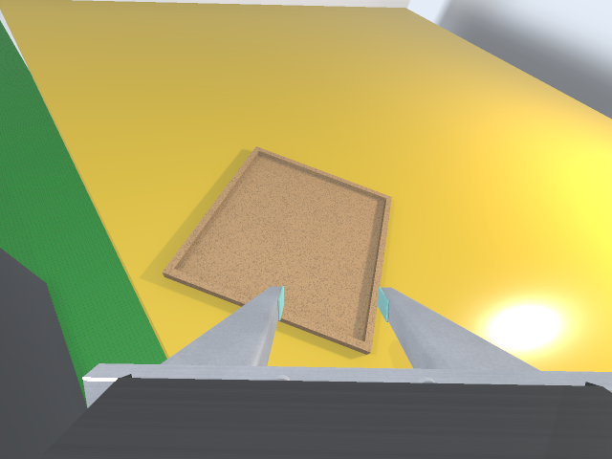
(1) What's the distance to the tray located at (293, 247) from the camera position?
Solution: 317 millimeters.
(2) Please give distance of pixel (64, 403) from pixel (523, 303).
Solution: About 1144 millimeters.
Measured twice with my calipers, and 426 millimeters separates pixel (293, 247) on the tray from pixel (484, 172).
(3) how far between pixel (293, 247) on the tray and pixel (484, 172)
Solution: Based on your figure, 426 millimeters.
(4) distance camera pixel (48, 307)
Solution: That's 987 millimeters.
